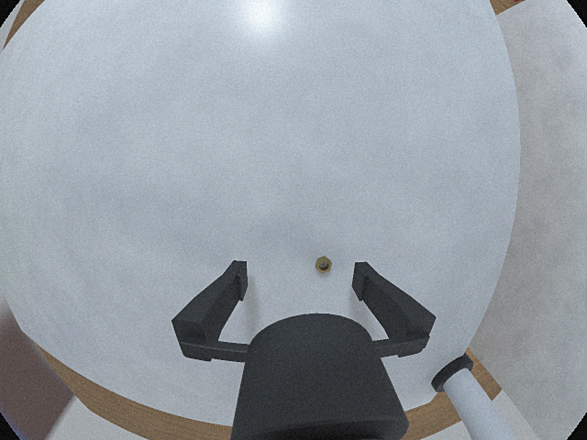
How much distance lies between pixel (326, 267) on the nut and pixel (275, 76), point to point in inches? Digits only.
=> 6.7
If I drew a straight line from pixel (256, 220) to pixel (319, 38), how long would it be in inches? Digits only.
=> 6.7
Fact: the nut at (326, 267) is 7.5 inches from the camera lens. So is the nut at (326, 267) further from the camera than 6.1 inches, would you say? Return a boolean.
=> true
